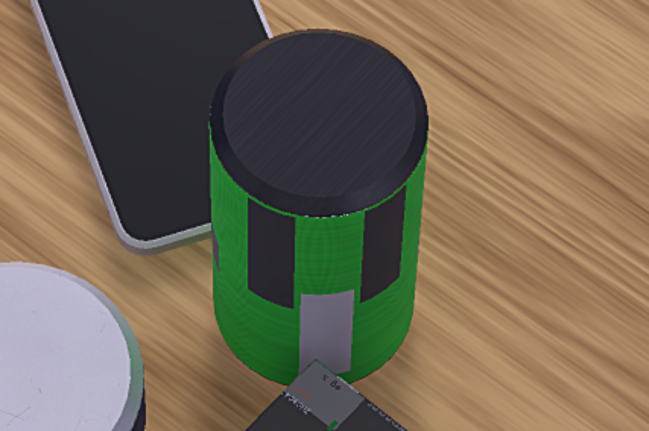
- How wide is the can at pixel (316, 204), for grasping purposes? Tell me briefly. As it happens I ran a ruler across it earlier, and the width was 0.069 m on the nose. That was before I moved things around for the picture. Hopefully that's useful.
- According to the information above, 0.069 m.
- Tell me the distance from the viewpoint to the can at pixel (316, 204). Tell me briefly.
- 1.085 m.
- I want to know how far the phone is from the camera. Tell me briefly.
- The depth is 1.264 m.
